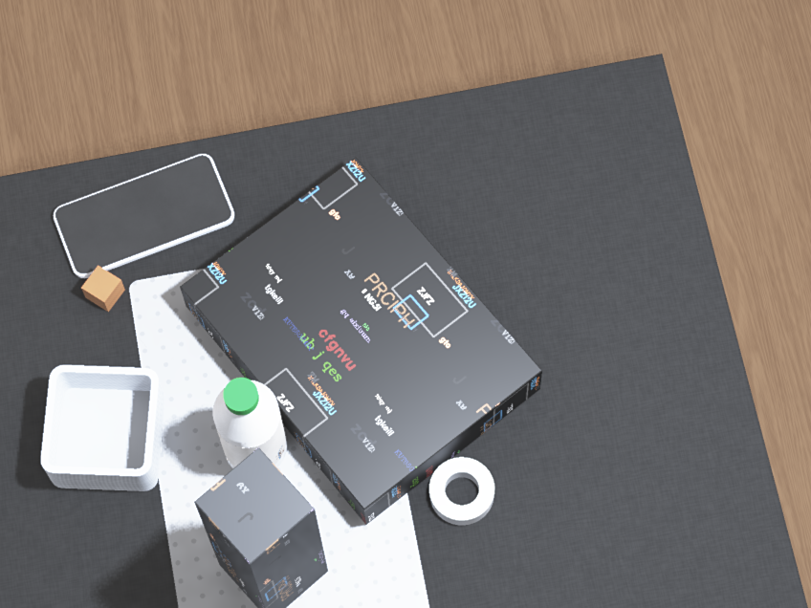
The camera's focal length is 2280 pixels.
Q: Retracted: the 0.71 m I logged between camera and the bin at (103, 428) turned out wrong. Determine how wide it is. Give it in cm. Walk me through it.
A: Distance ≈ 205.6 cm
Opposite edges: (45, 425), (162, 431)
Apparent size = √((162 − 45)² + (431 − 425)²) = 117 px
Actual size = distance × apparent size / focal length = 205.6 × 117 / 2280 = 10.6 cm
